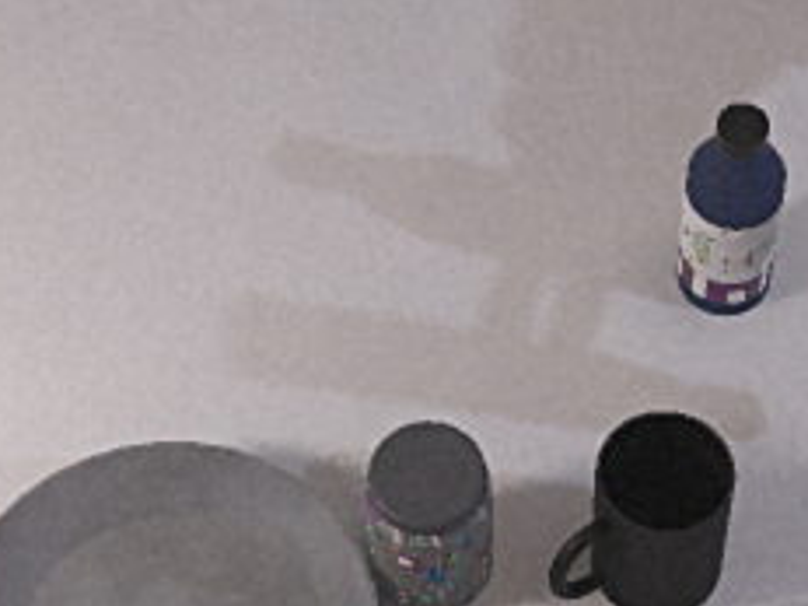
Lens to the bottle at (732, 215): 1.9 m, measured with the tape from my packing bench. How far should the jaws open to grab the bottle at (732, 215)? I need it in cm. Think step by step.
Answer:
Distance ~ 190.0 cm (your figure)
Opposite edges: (683, 203), (777, 213)
Size in the image = sqrt((777 - 683)**2 + (213 - 203)**2) = 95 px
Focal length ~ 2630 px
Actual size = distance * size in the image / focal length = 190.0 * 95 / 2630 = 6.9 cm
